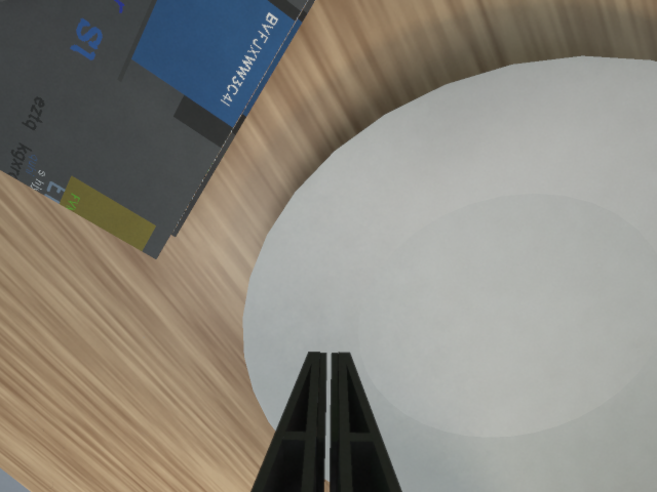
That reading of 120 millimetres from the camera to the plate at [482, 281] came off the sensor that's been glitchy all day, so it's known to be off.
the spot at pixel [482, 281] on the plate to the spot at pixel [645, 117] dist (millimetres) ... 87
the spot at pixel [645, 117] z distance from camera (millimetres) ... 153
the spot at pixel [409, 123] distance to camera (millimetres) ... 154
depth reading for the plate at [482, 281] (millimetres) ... 200
